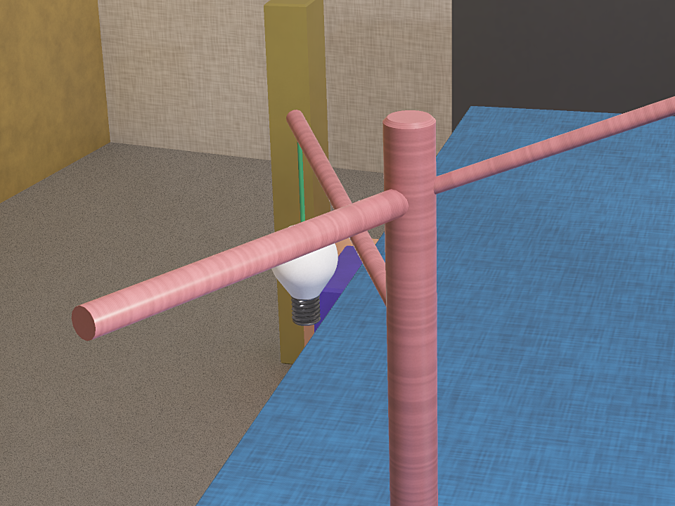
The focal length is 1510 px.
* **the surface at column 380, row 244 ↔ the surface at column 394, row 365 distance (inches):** 33
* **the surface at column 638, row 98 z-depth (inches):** 111.8
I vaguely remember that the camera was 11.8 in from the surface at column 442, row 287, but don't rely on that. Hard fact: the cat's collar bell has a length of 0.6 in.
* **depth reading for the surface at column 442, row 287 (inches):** 56.4
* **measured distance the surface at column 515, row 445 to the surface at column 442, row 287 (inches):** 12.1
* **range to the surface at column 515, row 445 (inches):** 45.3
